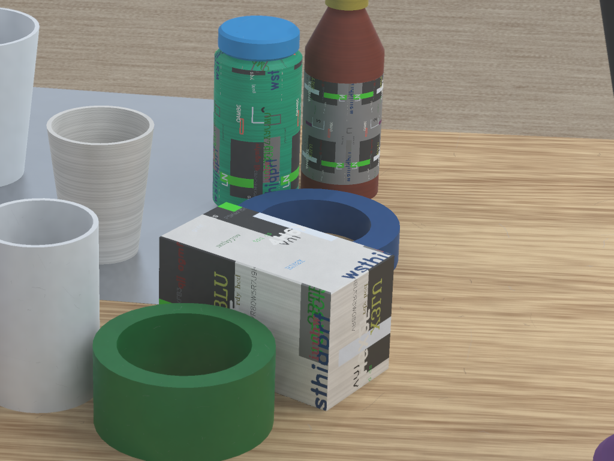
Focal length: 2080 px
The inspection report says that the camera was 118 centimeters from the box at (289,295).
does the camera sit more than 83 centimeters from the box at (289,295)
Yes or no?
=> yes
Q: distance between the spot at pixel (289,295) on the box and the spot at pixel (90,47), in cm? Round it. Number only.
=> 341
